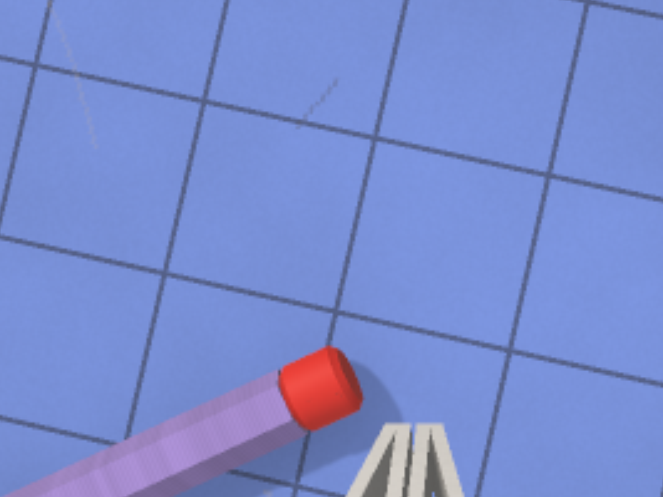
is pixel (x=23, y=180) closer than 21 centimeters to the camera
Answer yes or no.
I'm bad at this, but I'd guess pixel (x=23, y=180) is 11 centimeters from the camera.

Yes.

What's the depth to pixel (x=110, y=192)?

The camera sees pixel (x=110, y=192) at a depth of 16.1 centimeters.

